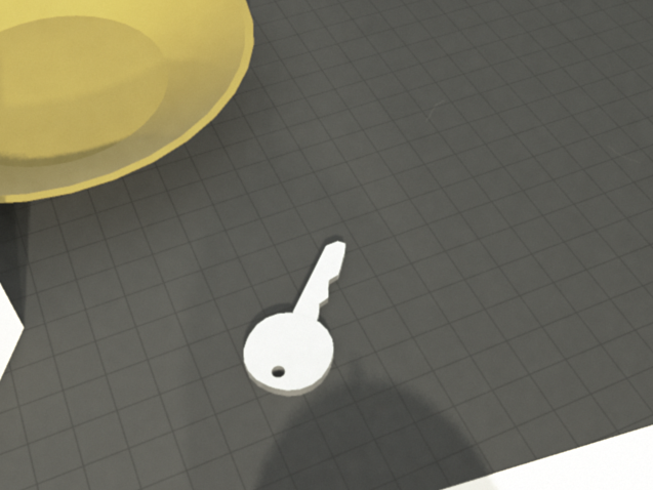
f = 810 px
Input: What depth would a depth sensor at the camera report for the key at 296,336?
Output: It's about 235 mm away.
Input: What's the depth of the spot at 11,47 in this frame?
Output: Roughly 318 mm.
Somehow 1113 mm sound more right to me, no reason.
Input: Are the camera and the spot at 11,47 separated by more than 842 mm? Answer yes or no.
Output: No
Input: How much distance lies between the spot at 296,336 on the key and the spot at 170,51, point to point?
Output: Around 138 mm, point to point.
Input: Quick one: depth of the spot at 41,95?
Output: Roughly 300 mm from the viewpoint.
